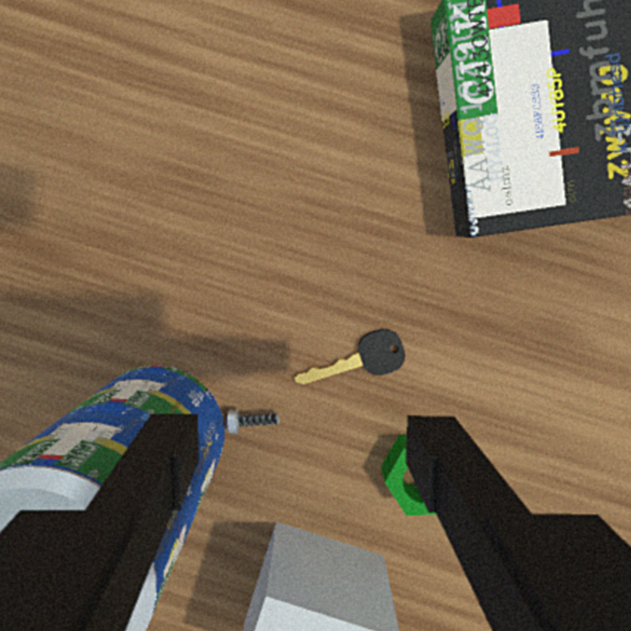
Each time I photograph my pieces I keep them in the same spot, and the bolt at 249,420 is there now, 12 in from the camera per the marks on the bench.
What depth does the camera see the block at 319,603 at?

11 in.

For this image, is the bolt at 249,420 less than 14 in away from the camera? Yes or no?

Yes.

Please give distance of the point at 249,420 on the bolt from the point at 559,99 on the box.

9 in.

